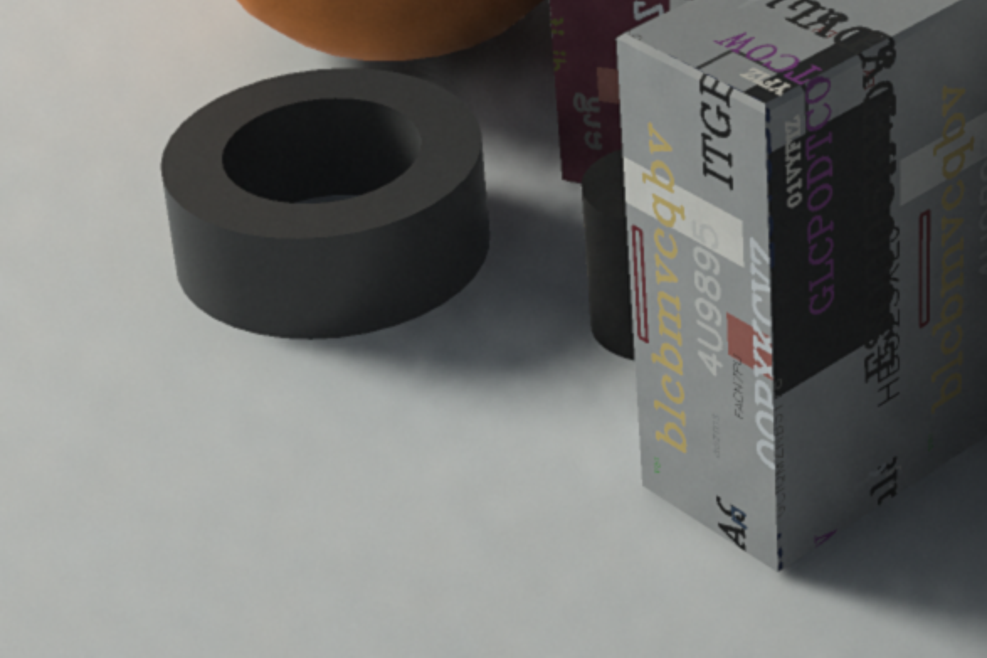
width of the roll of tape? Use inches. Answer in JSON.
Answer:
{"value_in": 2}
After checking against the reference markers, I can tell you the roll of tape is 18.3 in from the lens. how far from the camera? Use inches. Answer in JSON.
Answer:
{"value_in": 18.3}
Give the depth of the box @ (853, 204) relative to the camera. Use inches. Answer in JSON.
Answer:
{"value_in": 15.8}
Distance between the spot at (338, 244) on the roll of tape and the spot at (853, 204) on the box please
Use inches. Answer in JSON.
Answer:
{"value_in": 3.8}
